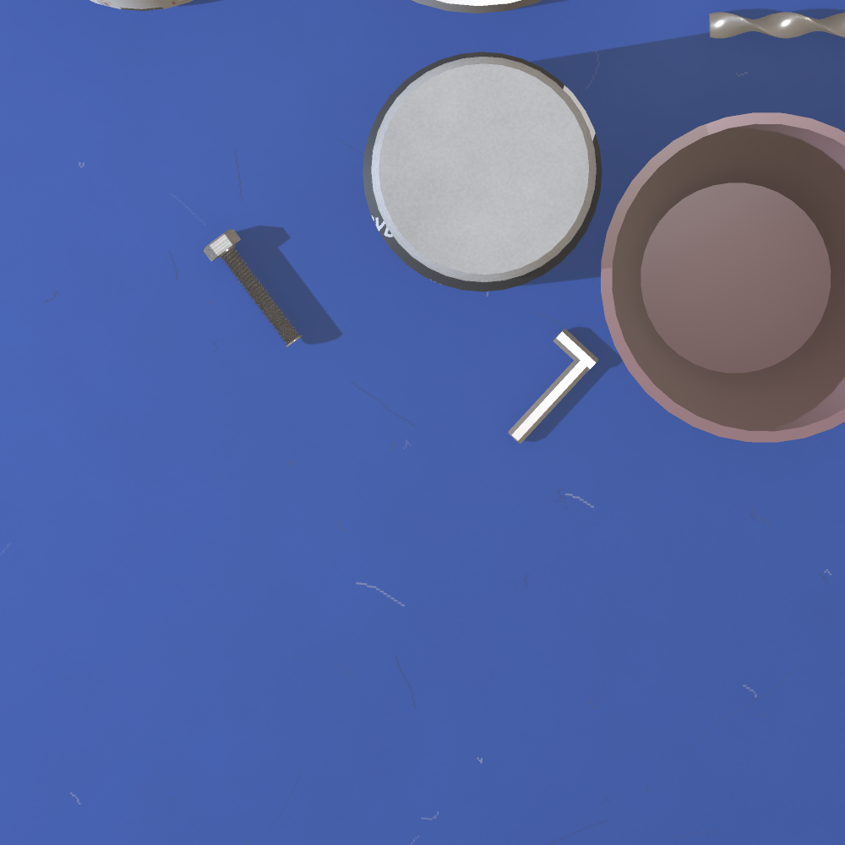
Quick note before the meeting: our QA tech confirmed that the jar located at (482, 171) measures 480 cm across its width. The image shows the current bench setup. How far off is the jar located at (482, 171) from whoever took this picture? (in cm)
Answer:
78 cm
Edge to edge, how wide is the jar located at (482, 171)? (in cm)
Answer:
That 480 cm doesn't fit this picture. I'd estimate 6 cm.
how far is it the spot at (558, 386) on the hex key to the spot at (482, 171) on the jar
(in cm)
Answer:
11 cm
